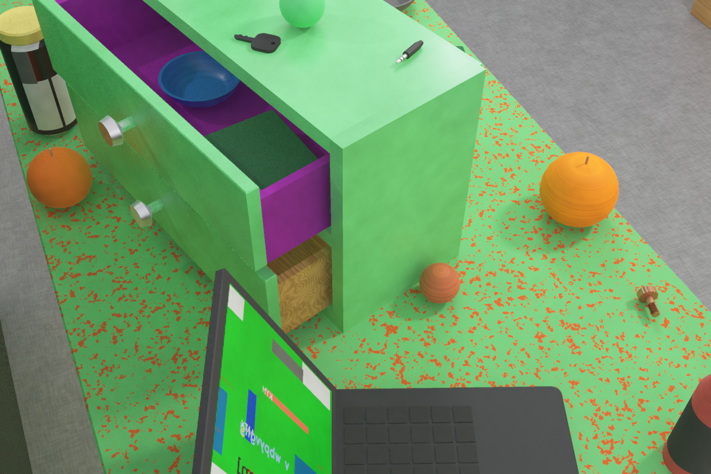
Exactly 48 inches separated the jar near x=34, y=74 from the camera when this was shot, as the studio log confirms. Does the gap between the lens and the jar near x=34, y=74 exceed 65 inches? No.
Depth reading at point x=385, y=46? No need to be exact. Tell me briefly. Depth: 38 inches.
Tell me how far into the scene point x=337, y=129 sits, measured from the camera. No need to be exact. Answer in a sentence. It's 34 inches away.
